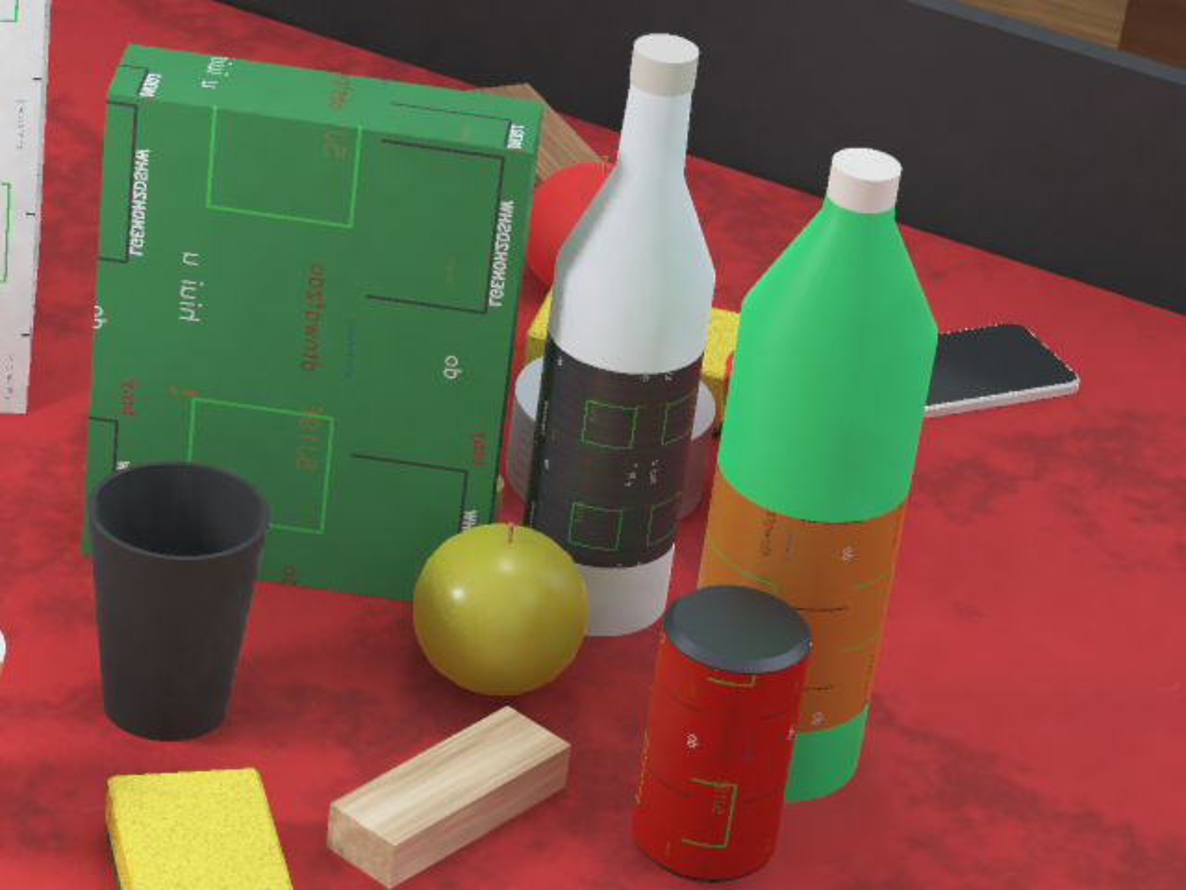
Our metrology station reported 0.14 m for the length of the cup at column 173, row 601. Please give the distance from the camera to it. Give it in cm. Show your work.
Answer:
Real size = 14.0 cm (your figure)
Opposite edges: (178, 462), (178, 740)
Size in pixels = 740 − 462 = 278 px
Focal length ≈ 3800 px
Distance = focal length × real size / size in pixels = 3800 × 14.0 / 278 = 191.4 cm
